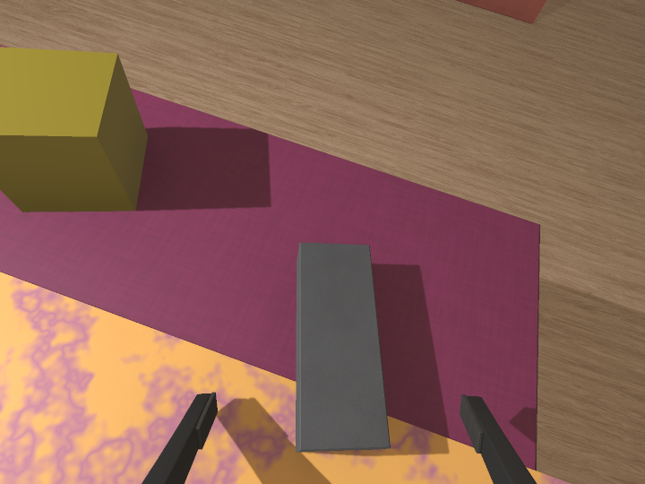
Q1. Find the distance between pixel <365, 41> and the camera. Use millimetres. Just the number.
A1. 1375

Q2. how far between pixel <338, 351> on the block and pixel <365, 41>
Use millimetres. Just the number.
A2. 1443

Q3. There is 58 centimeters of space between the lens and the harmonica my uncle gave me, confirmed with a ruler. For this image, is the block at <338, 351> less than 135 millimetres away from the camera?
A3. No.

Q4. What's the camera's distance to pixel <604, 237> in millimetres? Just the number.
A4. 1067

